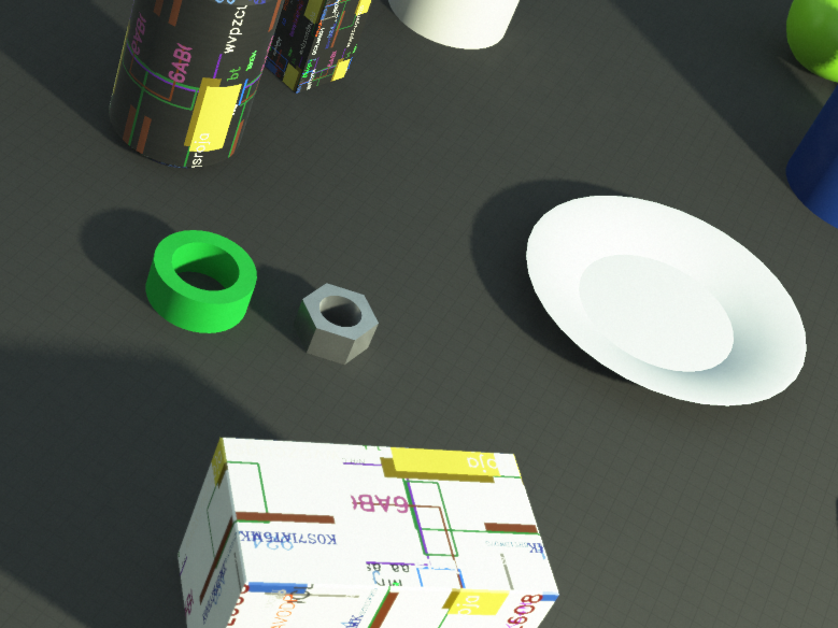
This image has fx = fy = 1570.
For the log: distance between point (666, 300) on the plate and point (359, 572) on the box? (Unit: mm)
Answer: Approximately 337 millimetres.
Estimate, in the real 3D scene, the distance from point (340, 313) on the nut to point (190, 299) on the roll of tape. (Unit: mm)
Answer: About 78 millimetres, straight-line.
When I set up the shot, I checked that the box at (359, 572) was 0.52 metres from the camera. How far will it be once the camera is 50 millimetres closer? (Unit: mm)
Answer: Going by the figure you gave, it's 470 millimetres.
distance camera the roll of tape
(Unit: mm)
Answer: 669 millimetres from the camera.
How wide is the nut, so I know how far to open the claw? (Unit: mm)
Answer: 34 millimetres
